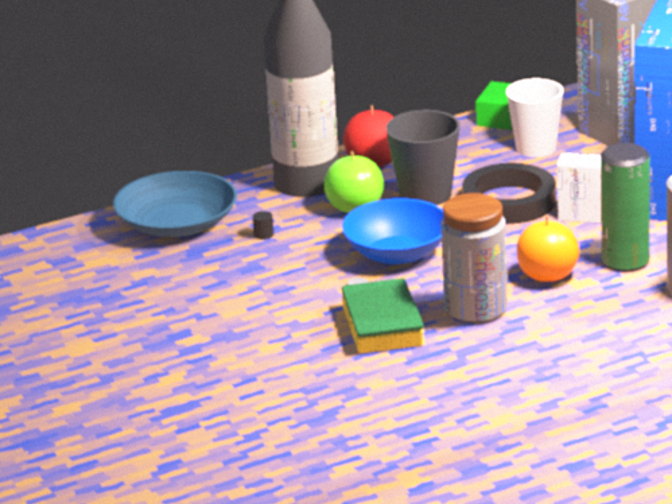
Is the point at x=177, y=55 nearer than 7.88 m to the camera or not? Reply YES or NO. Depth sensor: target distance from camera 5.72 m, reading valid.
YES
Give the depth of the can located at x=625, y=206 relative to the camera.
3.25 m
